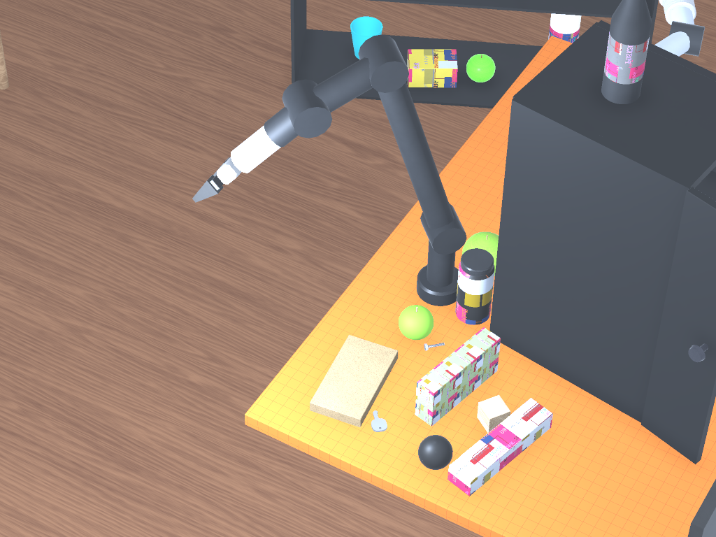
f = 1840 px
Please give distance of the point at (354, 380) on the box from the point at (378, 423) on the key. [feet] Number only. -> 0.3
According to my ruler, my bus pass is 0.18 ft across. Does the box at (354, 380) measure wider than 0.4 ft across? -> no
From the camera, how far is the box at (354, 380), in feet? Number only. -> 10.2
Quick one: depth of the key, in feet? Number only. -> 10.1
